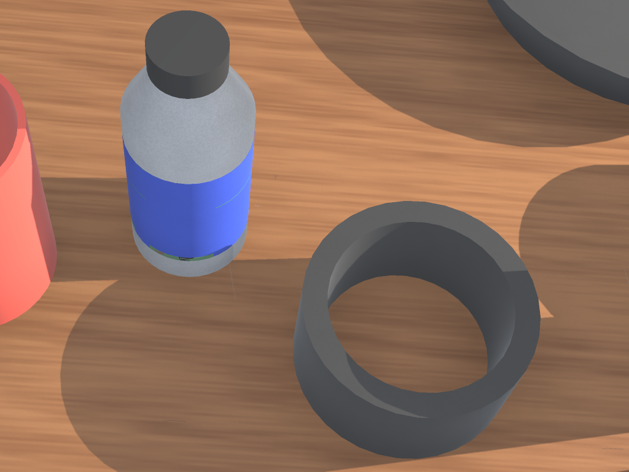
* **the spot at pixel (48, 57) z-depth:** 53.4 cm.
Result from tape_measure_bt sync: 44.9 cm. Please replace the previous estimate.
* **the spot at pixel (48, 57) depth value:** 44.9 cm.
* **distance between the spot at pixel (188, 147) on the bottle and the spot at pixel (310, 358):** 8.2 cm.
